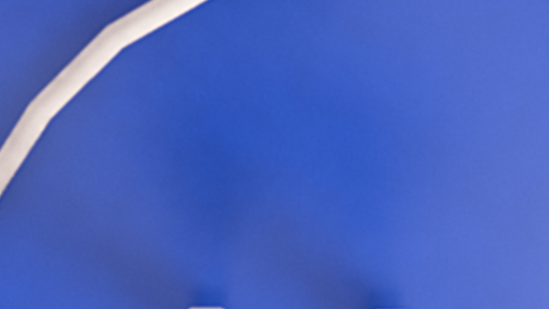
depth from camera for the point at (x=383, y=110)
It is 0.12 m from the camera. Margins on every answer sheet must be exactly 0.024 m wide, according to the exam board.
Depth: 0.12 m.
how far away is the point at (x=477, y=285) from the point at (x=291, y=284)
It comes to 0.038 m.
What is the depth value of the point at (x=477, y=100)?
Depth: 0.12 m.
